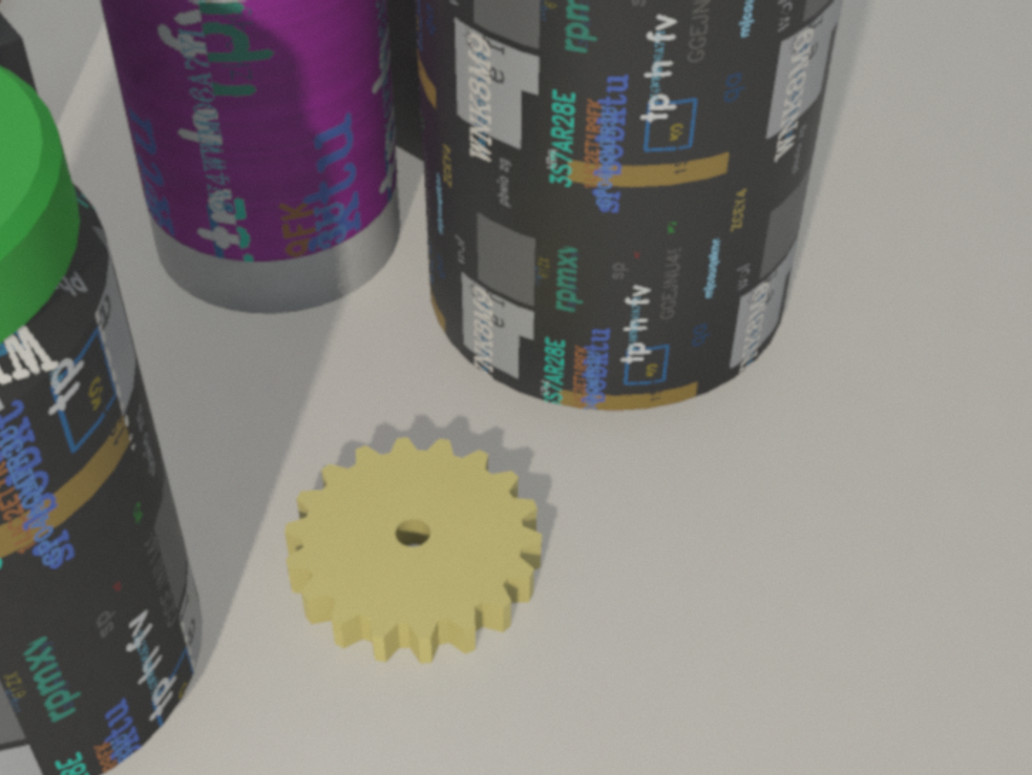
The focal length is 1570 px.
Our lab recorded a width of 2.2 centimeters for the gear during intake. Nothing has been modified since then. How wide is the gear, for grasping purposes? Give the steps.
Actual size = 2.2 cm (from the question)
There's nothing to calculate: the width is 2.2 cm.
